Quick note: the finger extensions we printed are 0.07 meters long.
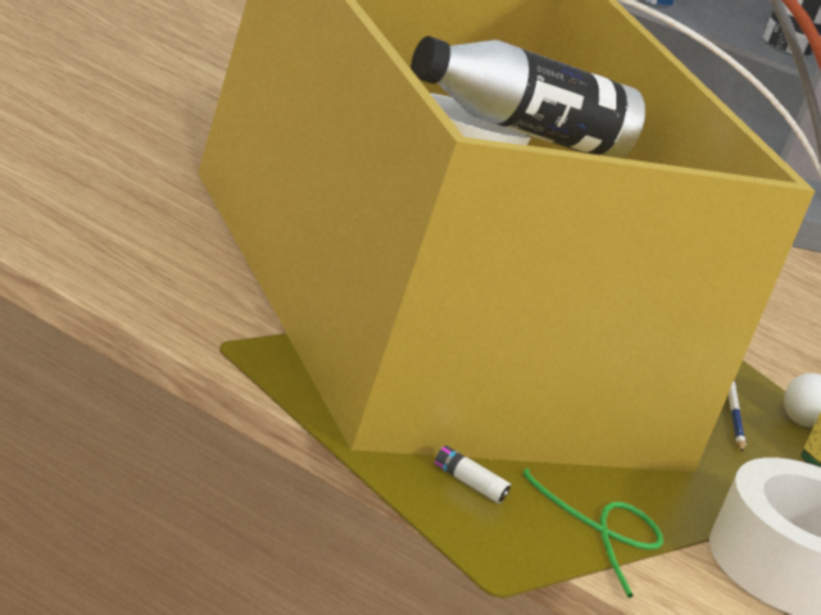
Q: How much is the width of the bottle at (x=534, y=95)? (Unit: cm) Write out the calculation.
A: Depth ≈ 143.3 cm
Opposite edges: (514, 130), (539, 56)
Apparent span = √((539 − 514)² + (130 − 56)²) = 78 px
Focal length ≈ 2100 px
Physical span = depth × apparent span ÷ focal length = 143.3 × 78 ÷ 2100 = 5.3 cm
